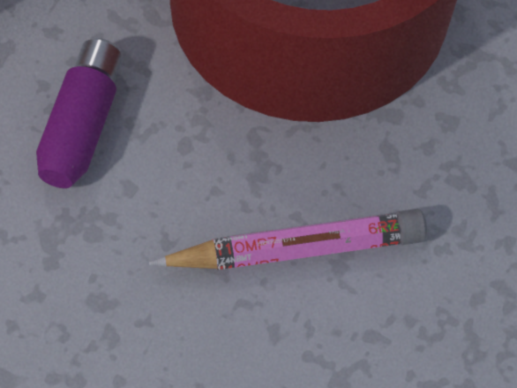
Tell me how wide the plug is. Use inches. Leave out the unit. 0.7
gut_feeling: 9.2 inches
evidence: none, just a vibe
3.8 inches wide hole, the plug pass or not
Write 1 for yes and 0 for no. 1
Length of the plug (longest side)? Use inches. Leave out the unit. 2
